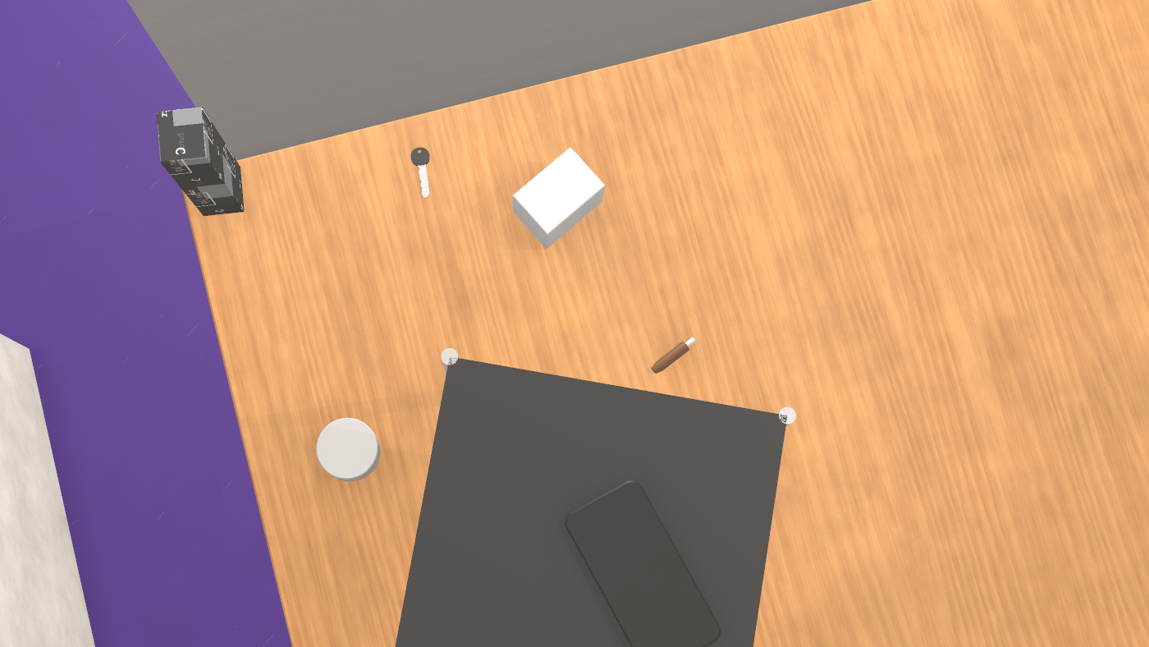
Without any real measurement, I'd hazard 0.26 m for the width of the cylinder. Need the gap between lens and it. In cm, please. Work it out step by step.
True span ≈ 6.1 cm
Edge pixels: (325, 427), (370, 472)
Span in pixels = √((370 - 325)² + (472 - 427)²) = 64 px
Focal length ≈ 1610 px
Distance from the camera = focal length · true span / span in pixels = 1610 · 6.1 / 64 = 153.5 cm
